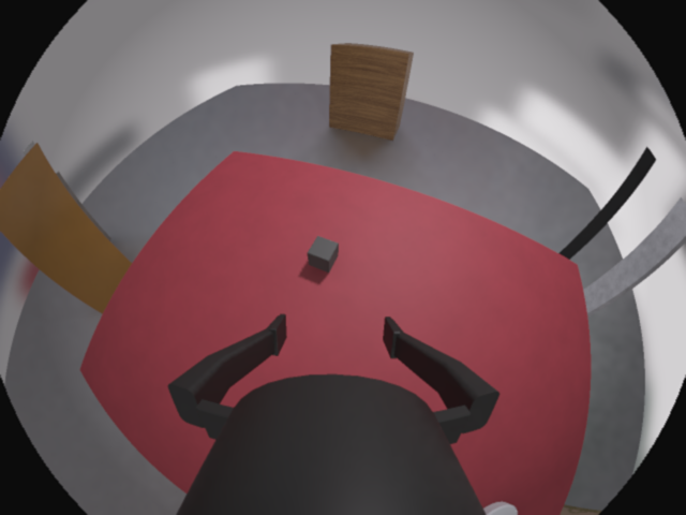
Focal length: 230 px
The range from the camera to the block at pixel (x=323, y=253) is 29.9 cm.
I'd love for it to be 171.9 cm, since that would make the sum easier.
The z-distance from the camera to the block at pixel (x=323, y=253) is 29.9 cm.
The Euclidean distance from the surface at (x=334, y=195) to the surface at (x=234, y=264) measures 21.7 cm.
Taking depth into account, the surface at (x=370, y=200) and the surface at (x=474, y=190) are 209.3 cm apart.
